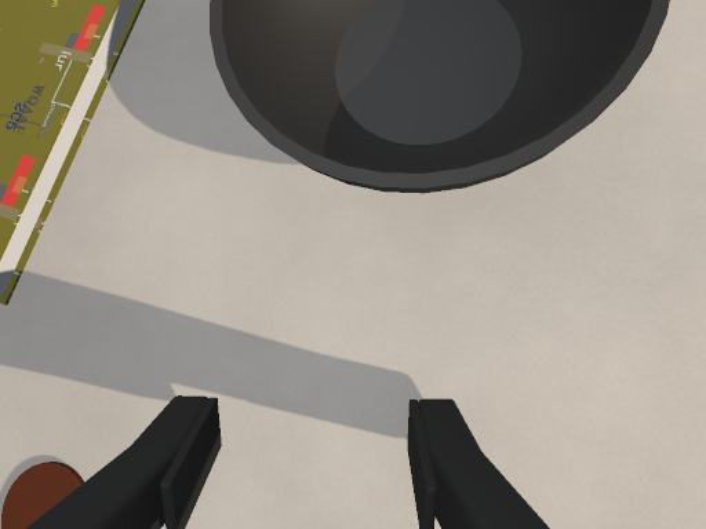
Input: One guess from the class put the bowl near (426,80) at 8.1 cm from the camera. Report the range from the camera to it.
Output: Around 12.3 cm
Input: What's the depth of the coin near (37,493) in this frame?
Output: Around 12.2 cm
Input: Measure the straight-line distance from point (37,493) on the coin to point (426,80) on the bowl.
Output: Around 15.2 cm
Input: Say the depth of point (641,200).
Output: Around 11 cm
